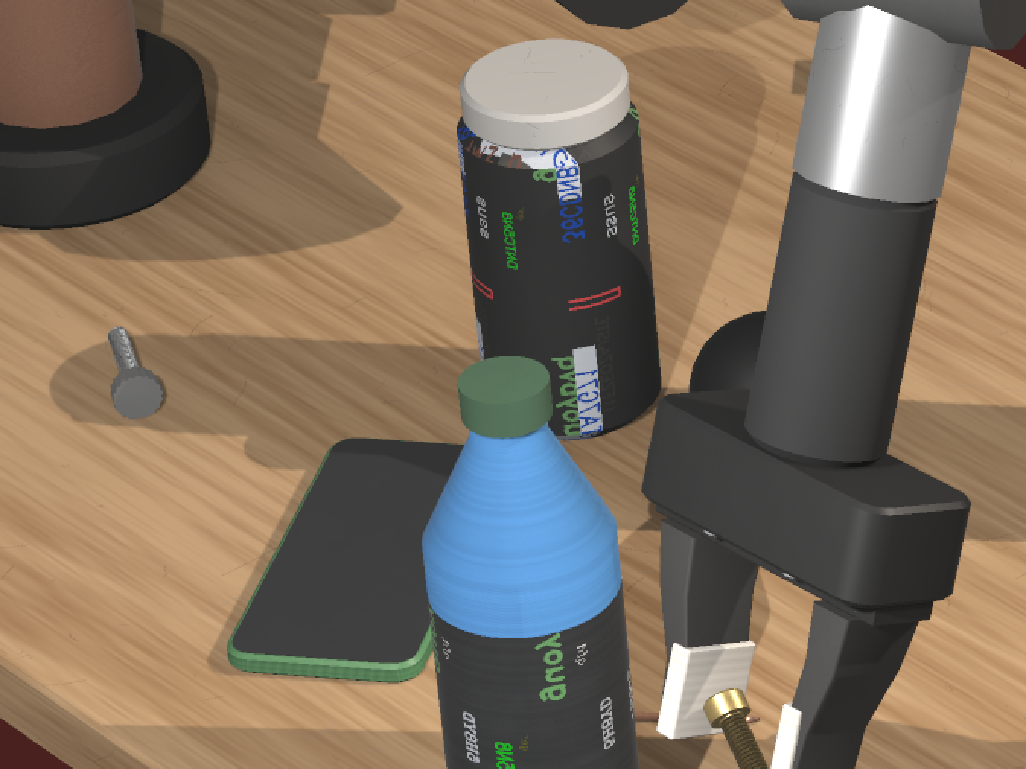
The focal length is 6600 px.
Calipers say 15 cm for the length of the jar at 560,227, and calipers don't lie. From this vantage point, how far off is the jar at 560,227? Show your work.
Physical size = 15.0 cm, as given
Endpoints: (540, 39), (576, 438)
Apparent size = sqrt((576 - 540)^2 + (438 - 39)^2) = 401 px
Distance = focal length * physical size / apparent size = 6600 * 15.0 / 401 = 246.9 cm
